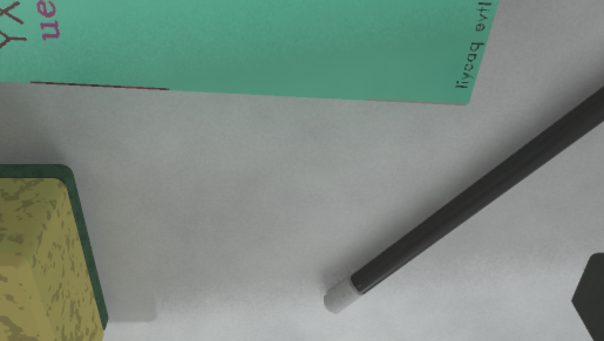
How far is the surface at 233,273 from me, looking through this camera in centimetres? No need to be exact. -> 18 centimetres
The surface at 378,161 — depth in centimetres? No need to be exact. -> 16 centimetres
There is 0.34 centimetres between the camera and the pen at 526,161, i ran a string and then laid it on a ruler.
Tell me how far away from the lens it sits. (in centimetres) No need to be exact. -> 0.34 centimetres can't be right. It looks like about 16 centimetres.
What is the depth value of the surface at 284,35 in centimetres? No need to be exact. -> 11 centimetres
